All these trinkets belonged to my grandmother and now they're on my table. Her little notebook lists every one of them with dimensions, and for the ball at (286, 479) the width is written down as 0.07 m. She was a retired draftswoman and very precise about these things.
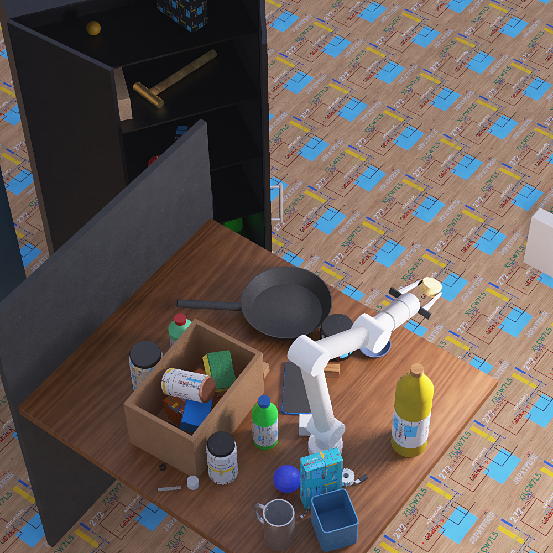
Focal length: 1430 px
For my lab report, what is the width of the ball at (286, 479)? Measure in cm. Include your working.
Actual size = 7.0 cm (as stated)
No estimate is needed, so the answer is 7.0 cm.
